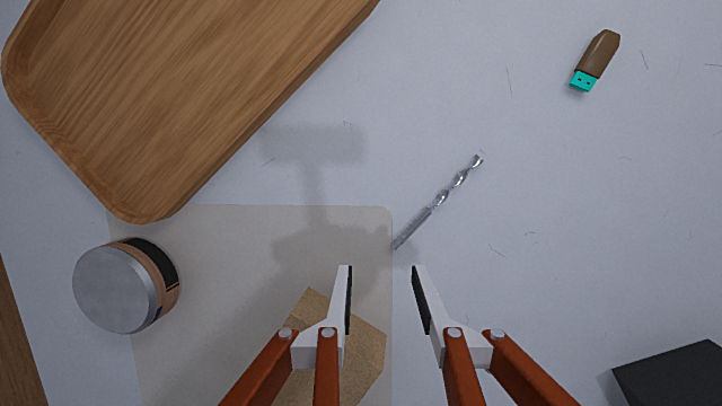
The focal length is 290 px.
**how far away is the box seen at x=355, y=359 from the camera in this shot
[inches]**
8.6

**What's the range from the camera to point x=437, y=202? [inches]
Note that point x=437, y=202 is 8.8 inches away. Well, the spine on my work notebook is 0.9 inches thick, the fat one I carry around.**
8.8

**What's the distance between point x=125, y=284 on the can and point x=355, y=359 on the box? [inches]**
8.1

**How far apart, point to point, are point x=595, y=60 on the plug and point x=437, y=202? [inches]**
5.4

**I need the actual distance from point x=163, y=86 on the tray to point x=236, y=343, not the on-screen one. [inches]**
9.7

